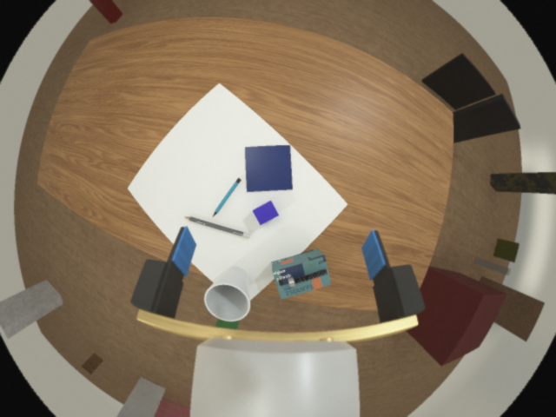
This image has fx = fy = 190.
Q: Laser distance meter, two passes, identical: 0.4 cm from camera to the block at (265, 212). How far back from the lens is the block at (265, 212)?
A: Roughly 33.6 cm. The 0.4 cm figure must have the wrong number or unit.
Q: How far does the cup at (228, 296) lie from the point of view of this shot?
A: about 33.7 cm
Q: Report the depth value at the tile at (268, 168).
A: about 35.8 cm
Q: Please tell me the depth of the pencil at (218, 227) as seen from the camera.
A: about 35.5 cm
